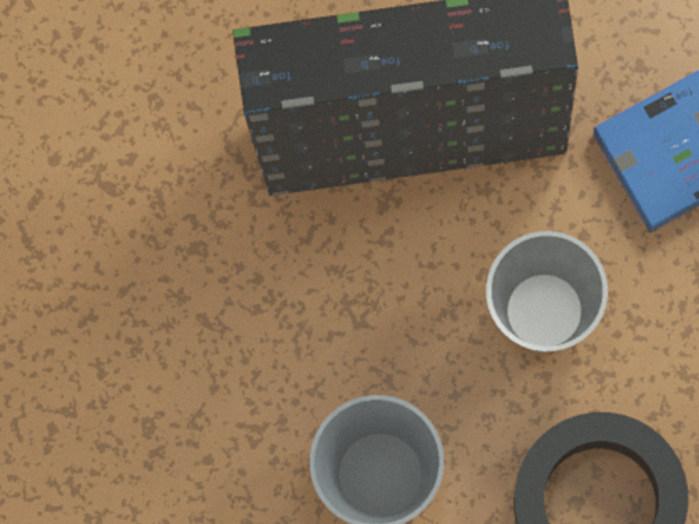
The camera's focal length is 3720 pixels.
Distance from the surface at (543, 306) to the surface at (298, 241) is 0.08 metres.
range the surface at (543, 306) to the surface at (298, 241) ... 0.08 metres.
